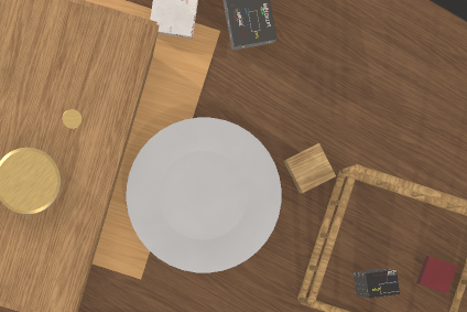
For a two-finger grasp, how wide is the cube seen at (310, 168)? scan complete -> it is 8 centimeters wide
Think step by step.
Physical size = 8.0 cm (as stated)
No estimate is needed, so the answer is 8.0 cm.
